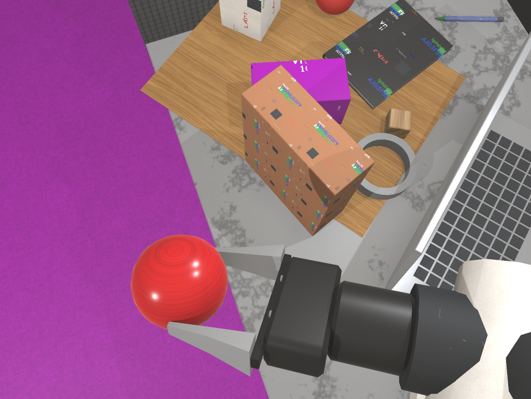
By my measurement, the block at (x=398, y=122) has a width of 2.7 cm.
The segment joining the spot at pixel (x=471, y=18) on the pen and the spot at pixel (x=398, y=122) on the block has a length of 18.4 cm.
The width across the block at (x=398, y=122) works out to 2.7 cm.
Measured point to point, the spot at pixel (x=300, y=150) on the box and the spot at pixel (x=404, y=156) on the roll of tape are 18.9 cm apart.
